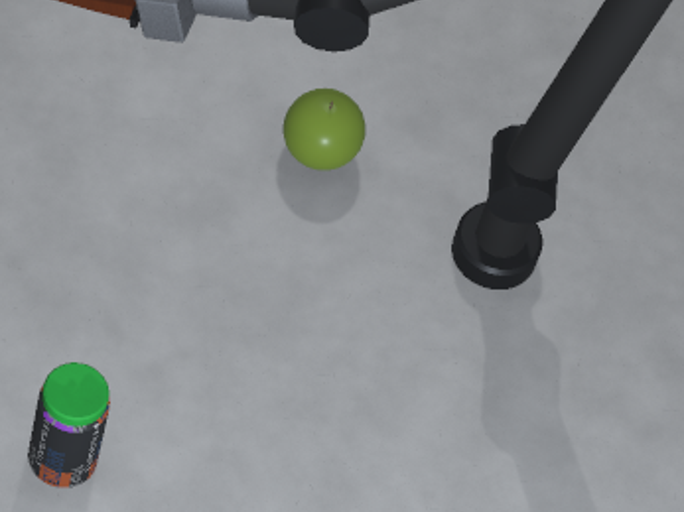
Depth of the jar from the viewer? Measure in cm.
342

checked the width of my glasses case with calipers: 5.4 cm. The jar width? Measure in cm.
6

